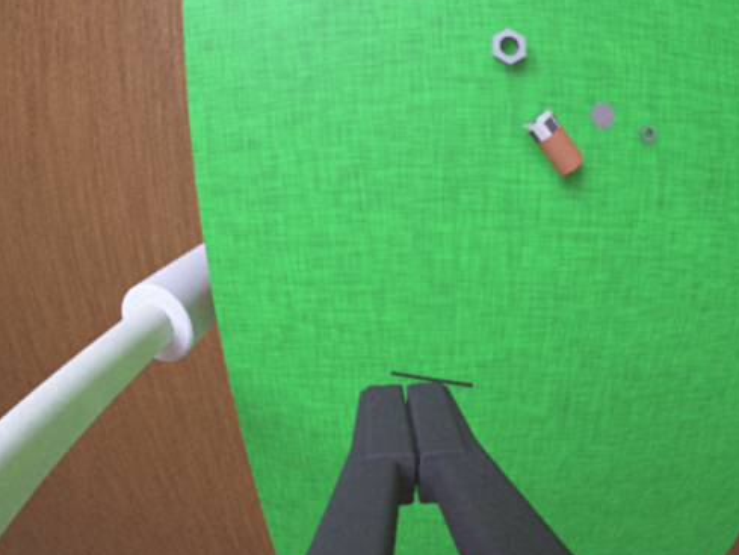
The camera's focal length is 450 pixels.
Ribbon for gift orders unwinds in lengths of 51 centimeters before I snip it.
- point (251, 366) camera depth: 45.7 centimeters.
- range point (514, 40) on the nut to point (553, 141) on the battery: 8.7 centimeters.
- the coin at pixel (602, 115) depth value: 32.5 centimeters.
